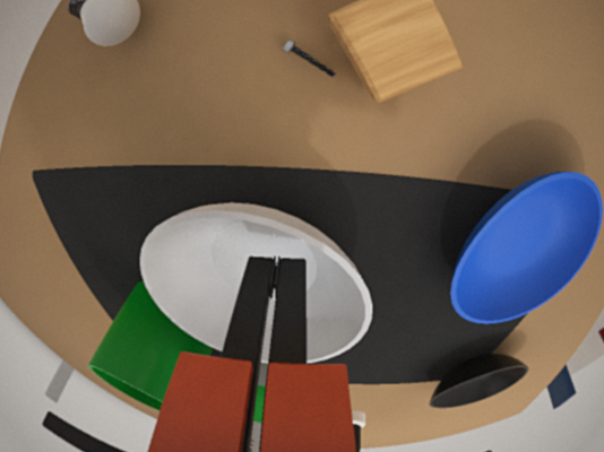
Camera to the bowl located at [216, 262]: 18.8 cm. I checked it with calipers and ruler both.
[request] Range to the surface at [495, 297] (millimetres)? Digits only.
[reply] 167
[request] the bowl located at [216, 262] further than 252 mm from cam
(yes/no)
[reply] no
